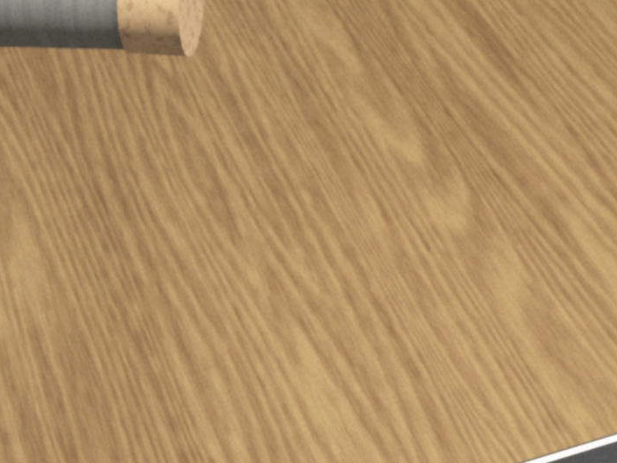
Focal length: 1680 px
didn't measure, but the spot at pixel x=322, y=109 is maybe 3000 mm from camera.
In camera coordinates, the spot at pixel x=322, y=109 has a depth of 2429 mm.
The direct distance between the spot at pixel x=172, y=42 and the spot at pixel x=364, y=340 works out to 1582 mm.
